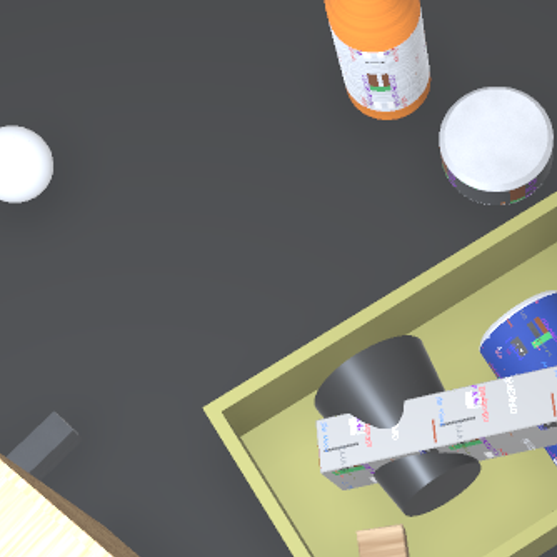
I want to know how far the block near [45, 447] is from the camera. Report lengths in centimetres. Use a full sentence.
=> The camera sees the block near [45, 447] at a depth of 112.9 centimetres.
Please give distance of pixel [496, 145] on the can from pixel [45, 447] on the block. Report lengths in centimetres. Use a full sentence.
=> A string stretched from pixel [496, 145] on the can to pixel [45, 447] on the block would measure 39.1 centimetres.
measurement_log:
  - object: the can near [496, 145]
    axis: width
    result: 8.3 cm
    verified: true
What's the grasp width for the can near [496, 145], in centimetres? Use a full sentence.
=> Edge to edge, the can near [496, 145] spans 8.3 centimetres.
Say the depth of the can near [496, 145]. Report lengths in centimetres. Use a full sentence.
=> The can near [496, 145] sits 118.3 centimetres from the camera.
